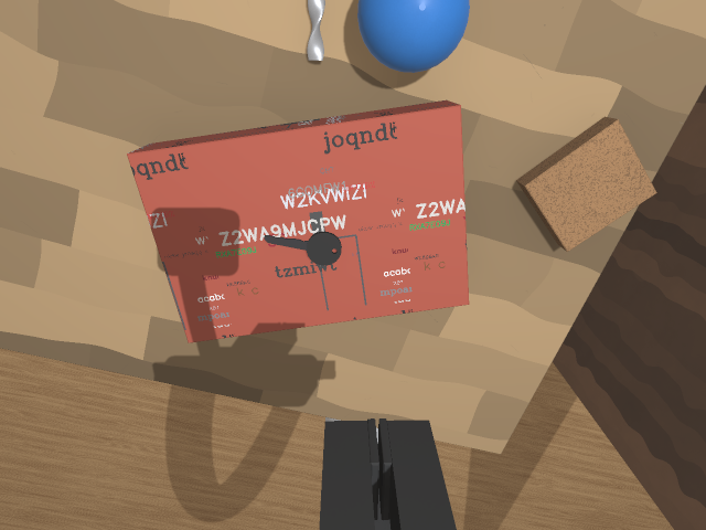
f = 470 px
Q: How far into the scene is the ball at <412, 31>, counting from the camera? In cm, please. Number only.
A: 27.6
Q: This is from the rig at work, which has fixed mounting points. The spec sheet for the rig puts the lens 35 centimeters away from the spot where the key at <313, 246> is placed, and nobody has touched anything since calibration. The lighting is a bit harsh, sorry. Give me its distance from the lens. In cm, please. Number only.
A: 35
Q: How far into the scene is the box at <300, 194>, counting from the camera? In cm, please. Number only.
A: 33.7
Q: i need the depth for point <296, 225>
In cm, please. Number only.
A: 34.6
